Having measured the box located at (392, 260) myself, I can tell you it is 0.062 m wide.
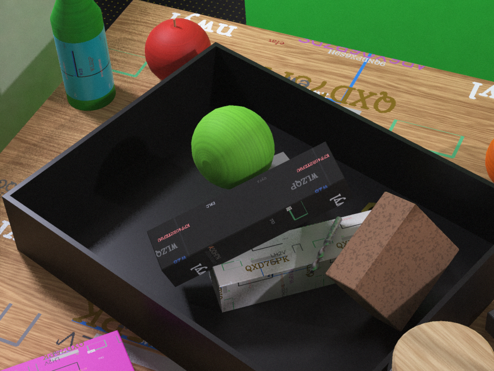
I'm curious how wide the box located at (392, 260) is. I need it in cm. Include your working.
Physical span = 6.2 cm (as stated)
There's nothing to calculate: the width is 6.2 cm.
